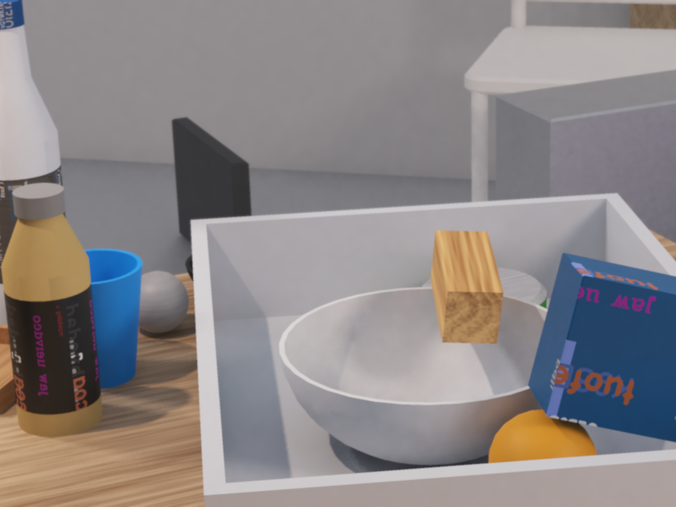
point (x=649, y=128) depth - 2.456 m
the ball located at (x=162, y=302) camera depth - 1.112 m
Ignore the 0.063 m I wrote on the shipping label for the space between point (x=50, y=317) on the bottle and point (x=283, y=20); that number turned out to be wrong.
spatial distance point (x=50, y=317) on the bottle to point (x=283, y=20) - 2.843 m
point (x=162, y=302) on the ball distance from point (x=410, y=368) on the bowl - 0.193 m
